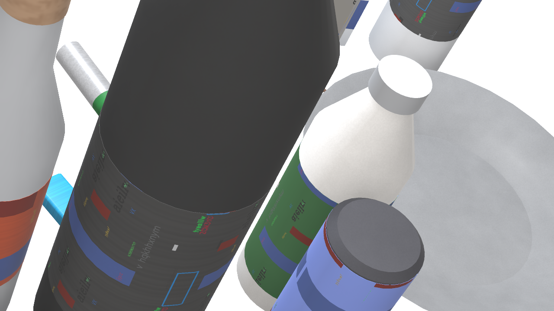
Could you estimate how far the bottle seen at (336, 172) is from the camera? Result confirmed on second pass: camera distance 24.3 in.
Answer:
24.3 in.
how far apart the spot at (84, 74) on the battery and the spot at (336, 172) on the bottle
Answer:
Approx. 8.5 in.
